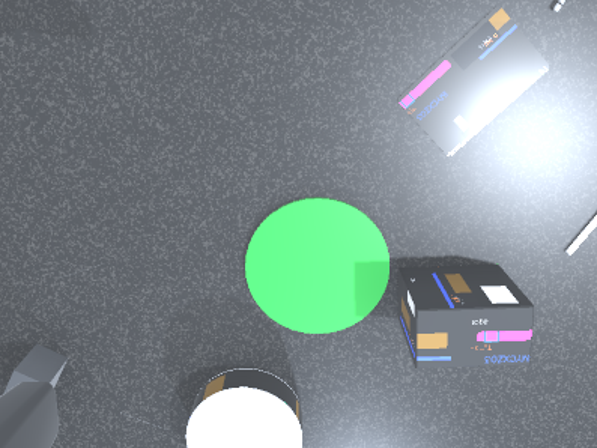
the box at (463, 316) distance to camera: 37.1 cm
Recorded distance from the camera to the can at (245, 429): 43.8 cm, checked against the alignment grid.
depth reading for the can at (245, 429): 43.8 cm
